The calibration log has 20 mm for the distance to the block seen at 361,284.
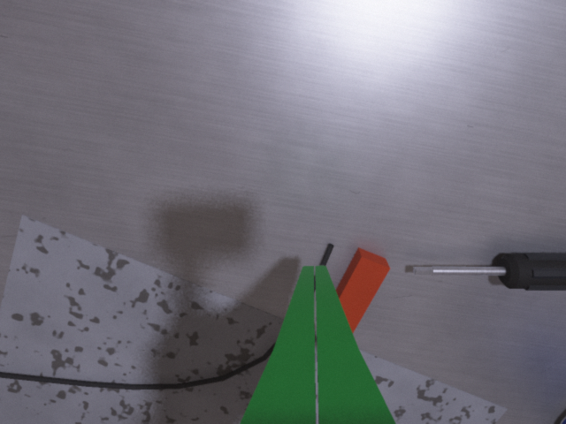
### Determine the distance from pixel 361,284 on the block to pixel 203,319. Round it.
10 cm

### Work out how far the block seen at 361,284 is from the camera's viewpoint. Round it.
About 20 cm, going by the photo. Is 20 mm a typo?

